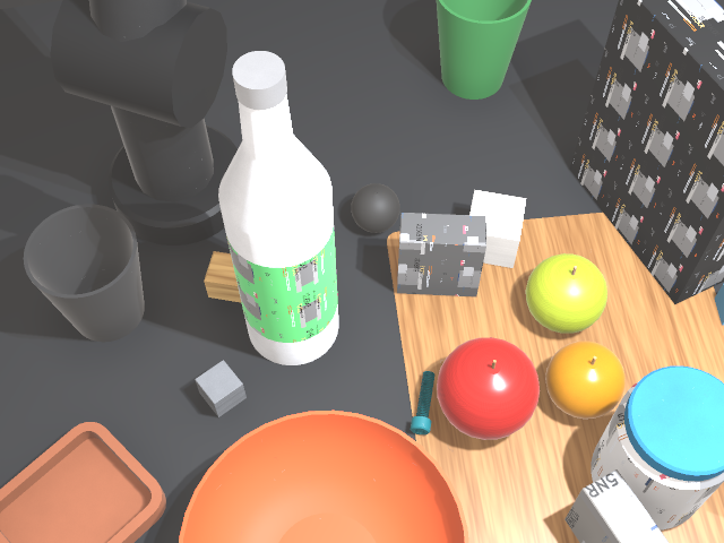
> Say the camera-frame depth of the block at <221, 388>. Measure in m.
0.737 m
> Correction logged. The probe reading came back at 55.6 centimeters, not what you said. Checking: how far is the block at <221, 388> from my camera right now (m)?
0.556 m
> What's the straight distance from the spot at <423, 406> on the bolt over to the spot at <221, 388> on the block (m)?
0.119 m
